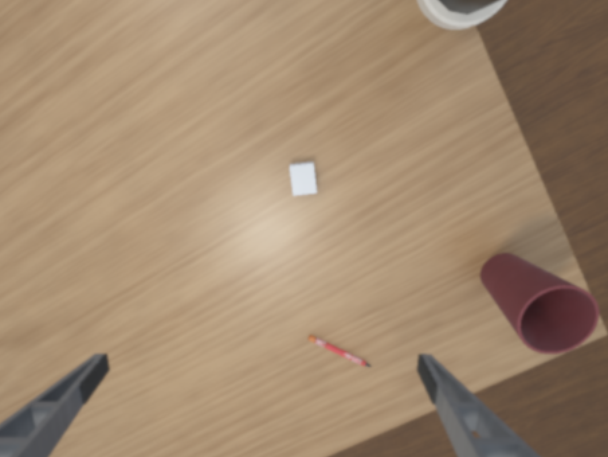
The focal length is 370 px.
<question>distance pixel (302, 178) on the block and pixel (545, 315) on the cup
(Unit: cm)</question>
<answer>30.2 cm</answer>
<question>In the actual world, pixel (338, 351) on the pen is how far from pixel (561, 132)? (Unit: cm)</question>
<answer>122.5 cm</answer>
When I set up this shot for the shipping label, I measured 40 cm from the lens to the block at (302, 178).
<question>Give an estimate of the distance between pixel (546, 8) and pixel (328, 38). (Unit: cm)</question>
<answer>114.8 cm</answer>
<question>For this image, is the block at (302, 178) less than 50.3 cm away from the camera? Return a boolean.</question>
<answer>True</answer>
